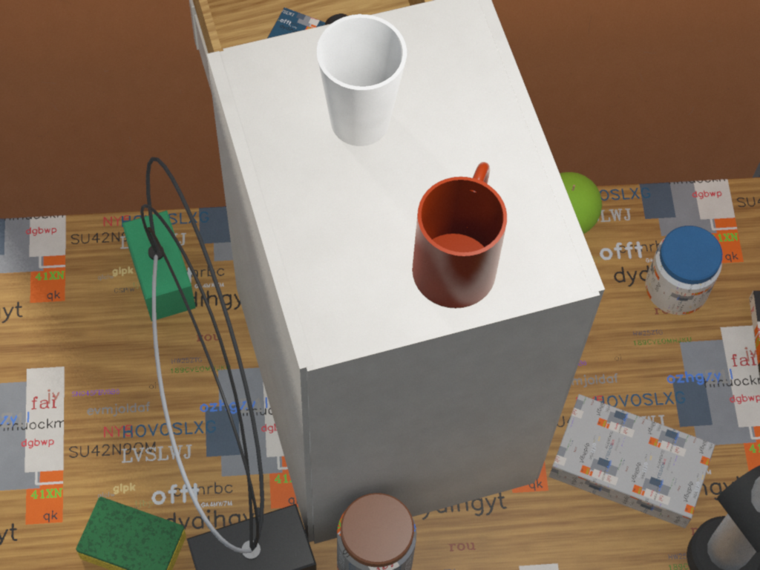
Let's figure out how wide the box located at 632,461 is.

It's about 0.1 m across.

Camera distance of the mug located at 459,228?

Its depth is about 1.36 m.

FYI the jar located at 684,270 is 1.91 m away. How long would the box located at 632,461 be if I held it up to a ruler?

0.17 m end to end.

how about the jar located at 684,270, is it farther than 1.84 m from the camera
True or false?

True

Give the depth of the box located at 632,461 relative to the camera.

The camera is 1.87 m from the box located at 632,461.

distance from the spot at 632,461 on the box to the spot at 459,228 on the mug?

It comes to 0.55 m.

